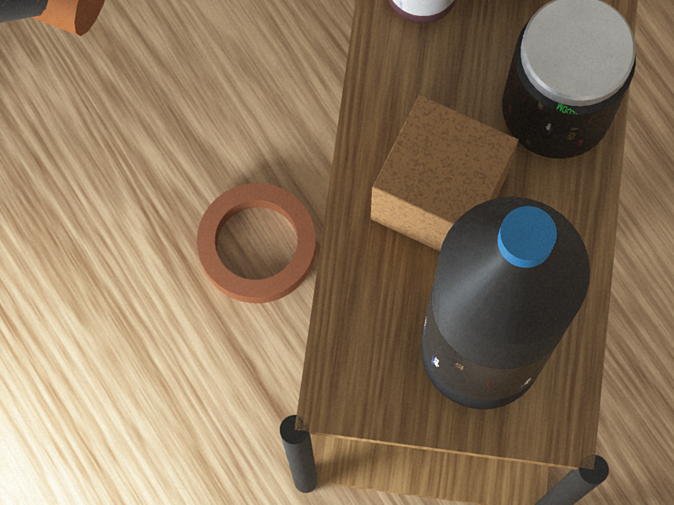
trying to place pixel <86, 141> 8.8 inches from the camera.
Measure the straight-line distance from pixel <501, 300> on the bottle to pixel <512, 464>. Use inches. 22.3
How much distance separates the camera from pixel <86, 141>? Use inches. 60
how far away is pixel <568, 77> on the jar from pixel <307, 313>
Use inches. 18.7
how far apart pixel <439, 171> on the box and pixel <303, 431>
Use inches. 8.2
